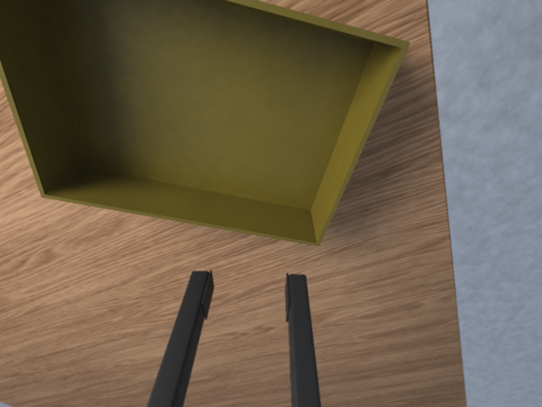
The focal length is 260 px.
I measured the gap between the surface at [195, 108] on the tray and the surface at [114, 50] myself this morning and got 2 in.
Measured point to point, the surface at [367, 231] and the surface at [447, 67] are 35 in apart.
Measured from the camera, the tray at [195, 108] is 6 in away.
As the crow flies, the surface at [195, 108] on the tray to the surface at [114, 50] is 2 in.
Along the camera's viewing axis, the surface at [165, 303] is 11 in out.
